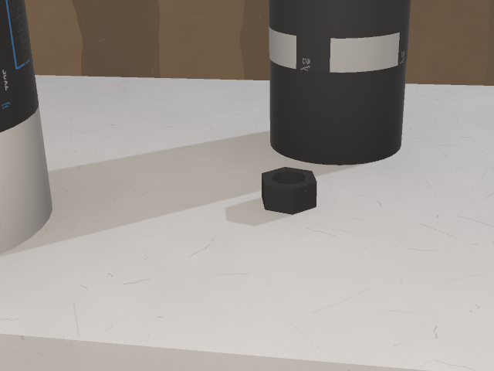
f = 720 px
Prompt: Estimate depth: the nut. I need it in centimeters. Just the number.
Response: 25.8

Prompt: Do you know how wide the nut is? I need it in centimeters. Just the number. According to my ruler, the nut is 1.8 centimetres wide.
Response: 1.8

